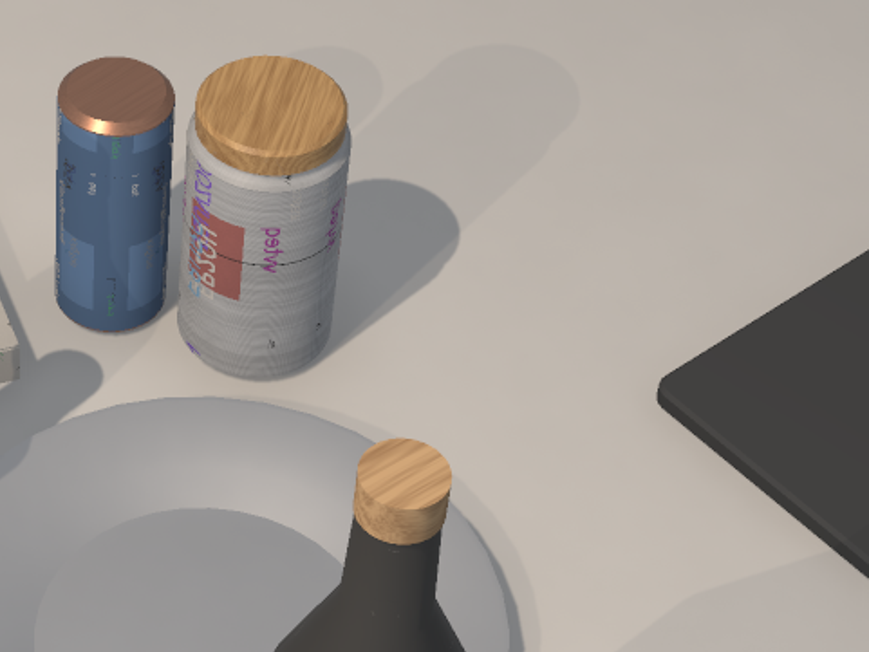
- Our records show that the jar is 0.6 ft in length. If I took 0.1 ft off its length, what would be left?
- 0.5 ft
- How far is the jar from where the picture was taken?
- 4.9 ft
